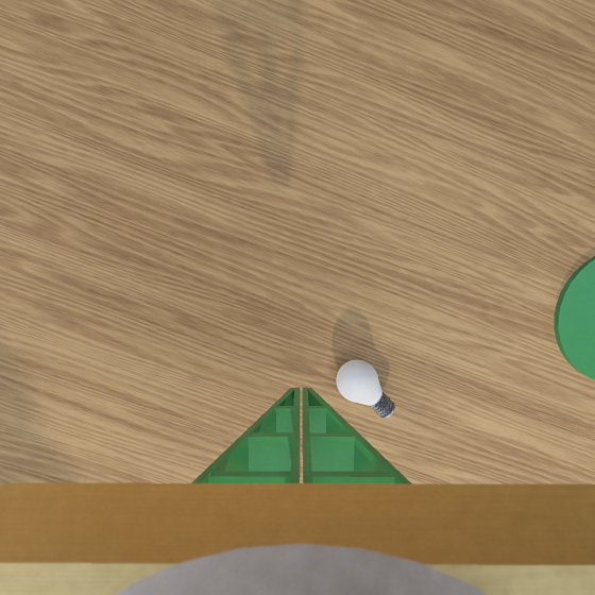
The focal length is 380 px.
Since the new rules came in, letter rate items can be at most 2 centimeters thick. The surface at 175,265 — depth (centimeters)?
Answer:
The surface at 175,265 sits about 22.3 centimeters away.
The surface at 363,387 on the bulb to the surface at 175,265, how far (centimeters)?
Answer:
12.9 centimeters
